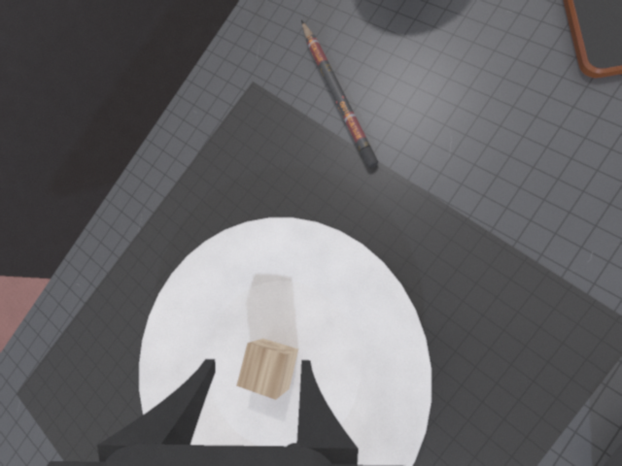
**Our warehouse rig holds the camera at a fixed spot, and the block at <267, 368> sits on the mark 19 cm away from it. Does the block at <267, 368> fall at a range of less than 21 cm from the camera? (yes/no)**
Yes

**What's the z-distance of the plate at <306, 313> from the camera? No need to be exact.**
About 21 cm

